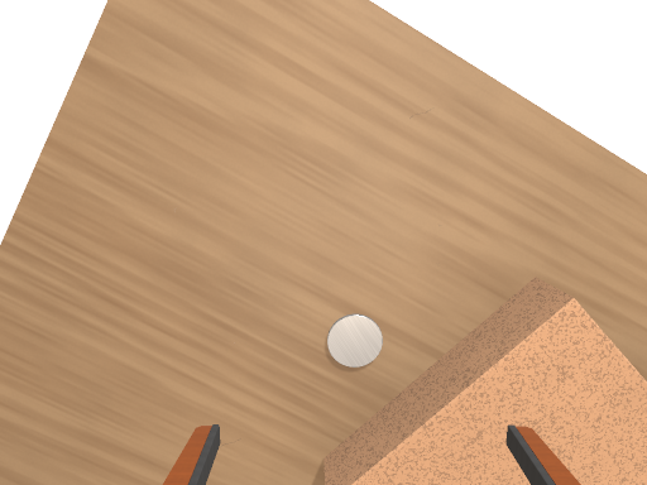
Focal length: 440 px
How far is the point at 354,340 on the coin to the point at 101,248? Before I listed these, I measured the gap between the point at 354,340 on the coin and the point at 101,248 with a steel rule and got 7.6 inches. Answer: 7.6 inches.
